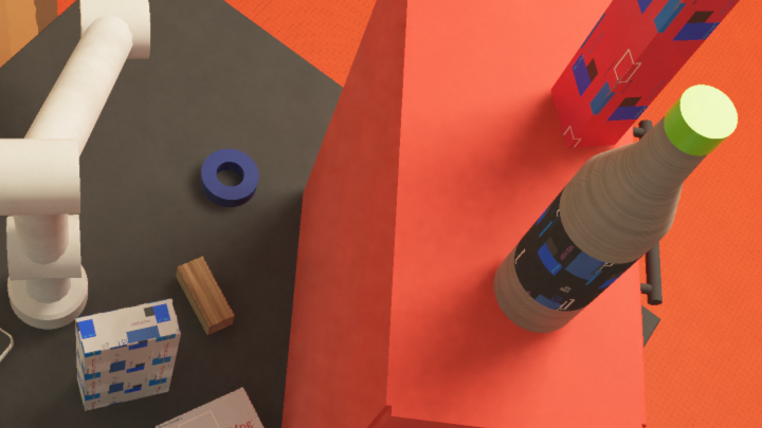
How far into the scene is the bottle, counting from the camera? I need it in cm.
59.6
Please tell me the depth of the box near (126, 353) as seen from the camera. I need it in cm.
100.5
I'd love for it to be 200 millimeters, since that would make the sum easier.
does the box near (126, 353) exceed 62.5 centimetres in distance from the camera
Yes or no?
yes
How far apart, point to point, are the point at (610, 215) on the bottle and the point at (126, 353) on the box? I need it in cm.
54.6
